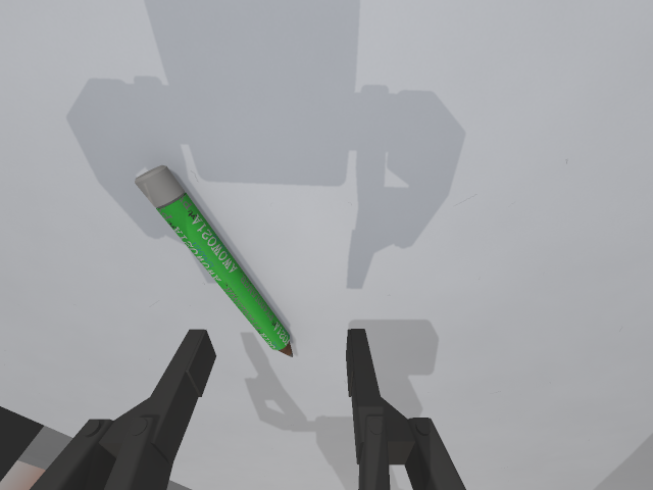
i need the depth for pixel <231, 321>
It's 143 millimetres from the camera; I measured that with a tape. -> The depth is 143 millimetres.
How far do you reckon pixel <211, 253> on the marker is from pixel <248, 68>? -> It comes to 64 millimetres.
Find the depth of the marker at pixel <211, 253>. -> 104 millimetres from the camera.
